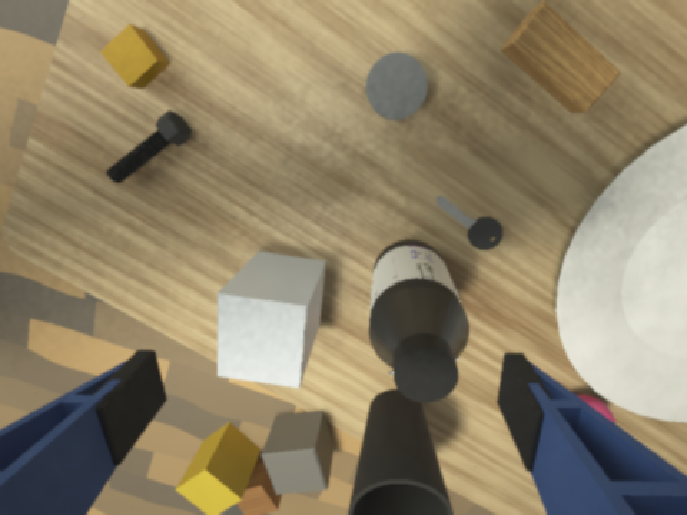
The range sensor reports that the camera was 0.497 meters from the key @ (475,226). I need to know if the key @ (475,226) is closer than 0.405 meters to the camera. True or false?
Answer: false
